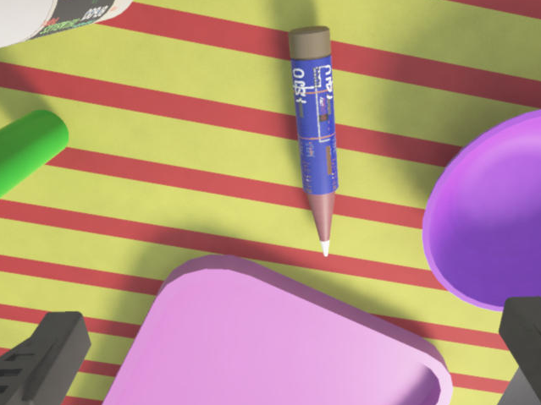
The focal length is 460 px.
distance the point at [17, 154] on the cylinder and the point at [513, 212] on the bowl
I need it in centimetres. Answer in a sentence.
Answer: Between the point at [17, 154] on the cylinder and the point at [513, 212] on the bowl, the distance is 23.4 centimetres.
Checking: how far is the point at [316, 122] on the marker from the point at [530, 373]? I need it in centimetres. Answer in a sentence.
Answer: From the point at [316, 122] on the marker to the point at [530, 373] it is 13.2 centimetres.
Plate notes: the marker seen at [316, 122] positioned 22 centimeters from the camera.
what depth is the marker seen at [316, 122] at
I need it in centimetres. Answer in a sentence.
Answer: In camera coordinates, the marker seen at [316, 122] has a depth of 22 centimetres.
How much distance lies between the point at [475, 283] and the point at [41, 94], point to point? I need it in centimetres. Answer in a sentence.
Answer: The Euclidean distance from the point at [475, 283] to the point at [41, 94] measures 25.1 centimetres.
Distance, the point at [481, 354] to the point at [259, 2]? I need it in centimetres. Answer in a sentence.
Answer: A straight line from the point at [481, 354] to the point at [259, 2] would be 25.9 centimetres long.
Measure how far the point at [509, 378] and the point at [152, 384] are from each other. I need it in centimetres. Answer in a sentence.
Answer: The point at [509, 378] and the point at [152, 384] are 24.8 centimetres apart.
